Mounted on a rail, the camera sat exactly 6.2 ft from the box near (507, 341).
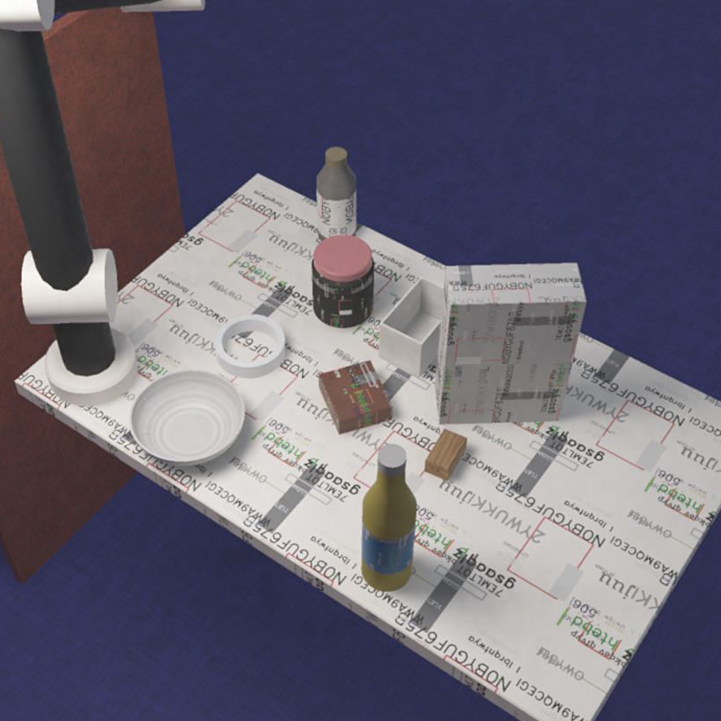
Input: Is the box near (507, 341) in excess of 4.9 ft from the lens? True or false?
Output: True.
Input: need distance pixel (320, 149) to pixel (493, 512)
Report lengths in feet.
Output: 7.9 ft.
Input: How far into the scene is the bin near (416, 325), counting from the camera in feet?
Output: 7.2 ft.
